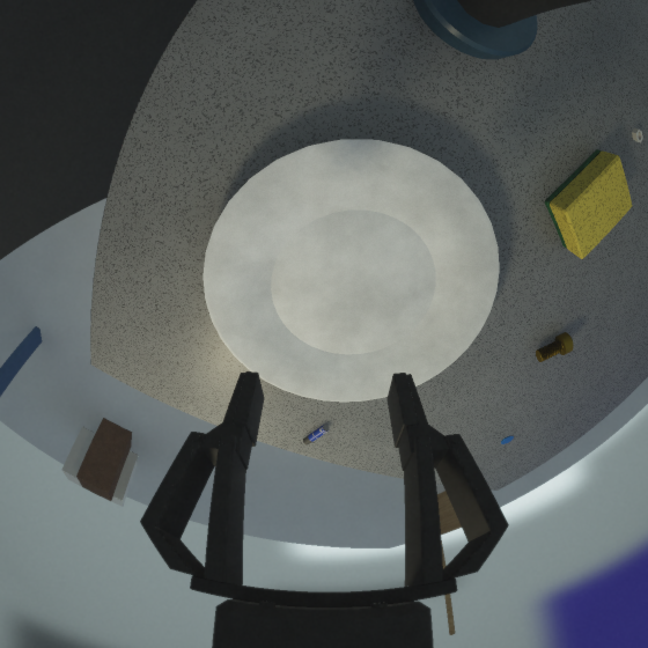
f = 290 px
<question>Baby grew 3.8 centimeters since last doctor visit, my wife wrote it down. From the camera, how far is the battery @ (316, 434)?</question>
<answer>34.4 centimeters</answer>
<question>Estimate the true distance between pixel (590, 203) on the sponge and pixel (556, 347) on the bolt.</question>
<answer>17.3 centimeters</answer>
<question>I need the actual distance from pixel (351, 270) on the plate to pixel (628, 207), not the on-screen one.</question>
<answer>27.4 centimeters</answer>
